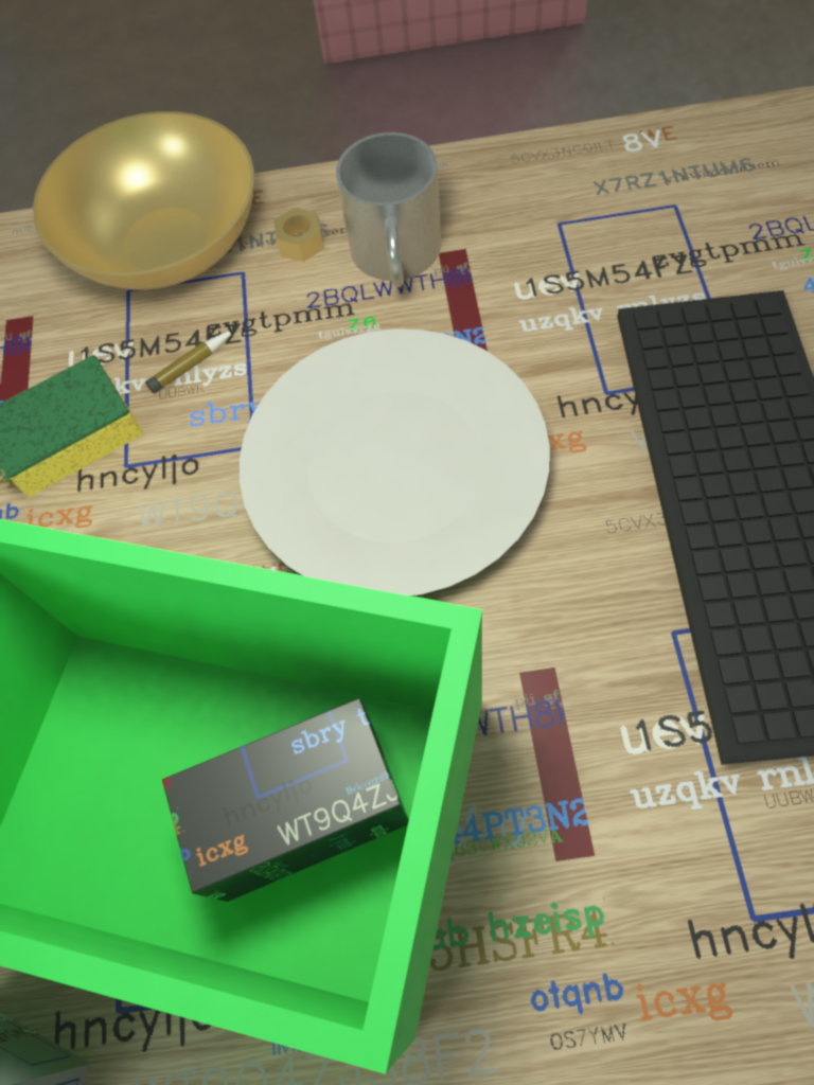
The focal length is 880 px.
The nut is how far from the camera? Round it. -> around 77 cm
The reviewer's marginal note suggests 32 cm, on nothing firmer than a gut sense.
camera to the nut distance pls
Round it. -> around 77 cm
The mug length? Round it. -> around 11 cm
